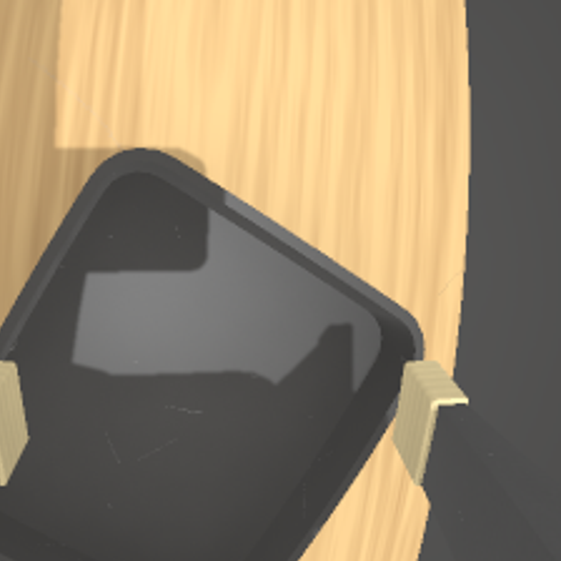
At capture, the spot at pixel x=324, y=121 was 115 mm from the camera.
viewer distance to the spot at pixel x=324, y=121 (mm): 115
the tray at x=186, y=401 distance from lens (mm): 108
